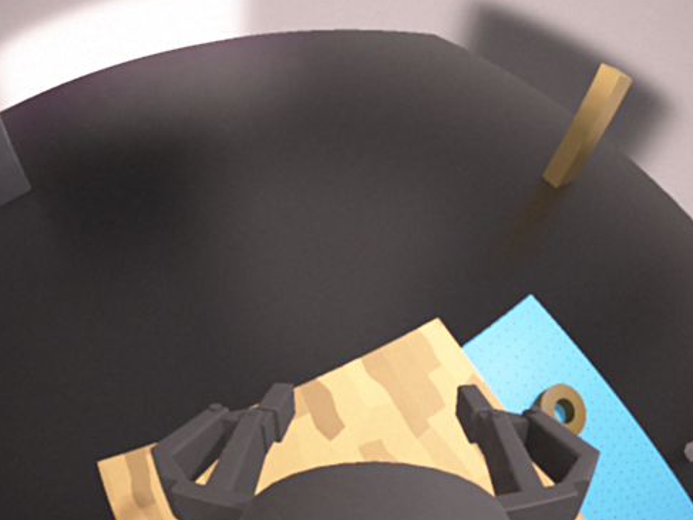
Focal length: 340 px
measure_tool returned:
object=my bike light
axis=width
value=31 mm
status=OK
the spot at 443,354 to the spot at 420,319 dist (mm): 964
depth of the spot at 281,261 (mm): 1395
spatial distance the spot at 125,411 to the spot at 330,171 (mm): 1507
